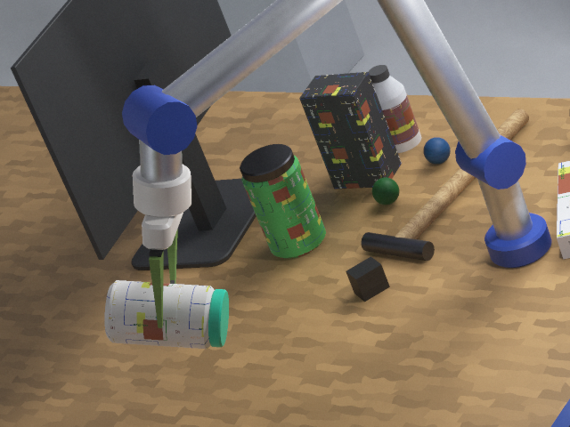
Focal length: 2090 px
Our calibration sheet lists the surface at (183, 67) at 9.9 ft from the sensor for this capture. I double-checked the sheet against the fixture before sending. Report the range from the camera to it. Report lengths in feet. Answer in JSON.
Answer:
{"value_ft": 9.9}
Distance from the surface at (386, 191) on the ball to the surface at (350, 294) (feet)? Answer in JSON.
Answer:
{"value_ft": 0.6}
